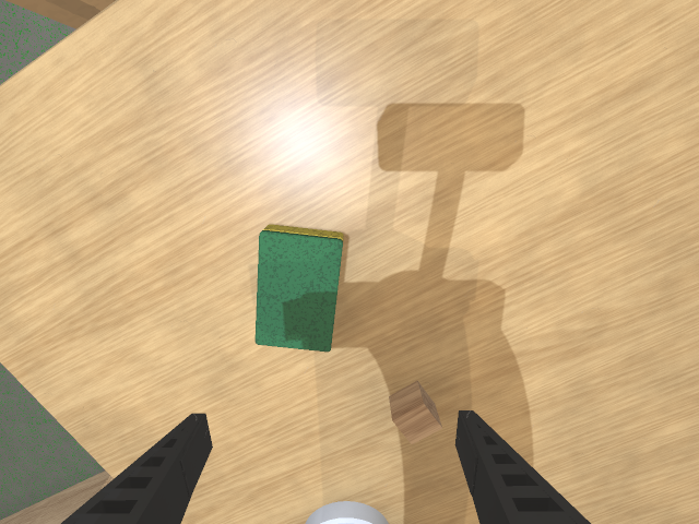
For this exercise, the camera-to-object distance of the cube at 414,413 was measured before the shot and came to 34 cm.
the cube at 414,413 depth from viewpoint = 34 cm
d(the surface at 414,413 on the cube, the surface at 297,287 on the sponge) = 16 cm
